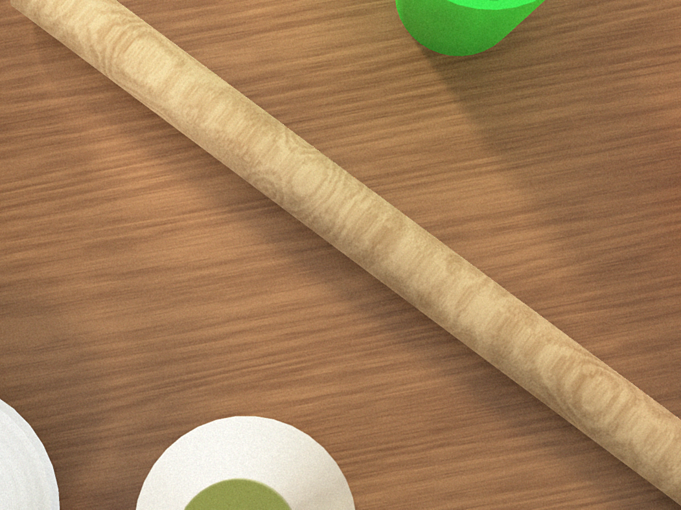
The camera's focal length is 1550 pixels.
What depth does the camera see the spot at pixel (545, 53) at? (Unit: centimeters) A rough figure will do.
59 centimetres
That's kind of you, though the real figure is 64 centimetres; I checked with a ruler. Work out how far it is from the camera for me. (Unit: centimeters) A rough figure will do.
64 centimetres
